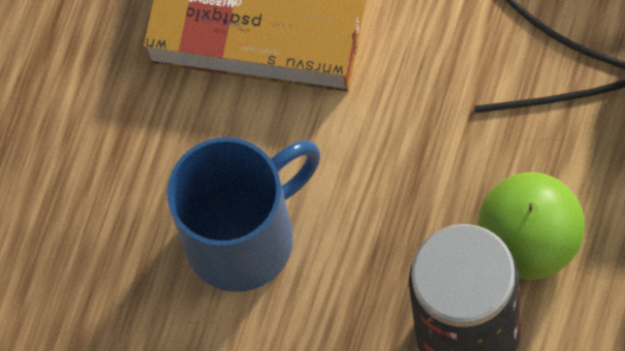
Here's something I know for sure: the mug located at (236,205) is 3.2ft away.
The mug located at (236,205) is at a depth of 3.2ft.
